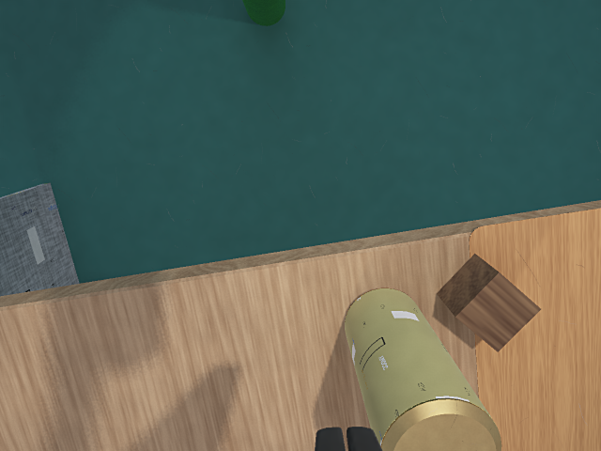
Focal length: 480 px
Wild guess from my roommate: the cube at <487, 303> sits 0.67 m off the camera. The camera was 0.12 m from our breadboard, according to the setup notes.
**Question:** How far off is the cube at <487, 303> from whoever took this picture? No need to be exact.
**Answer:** The camera is 0.29 m from the cube at <487, 303>.

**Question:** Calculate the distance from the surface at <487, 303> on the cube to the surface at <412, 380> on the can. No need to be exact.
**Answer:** That's roughly 0.1 m.

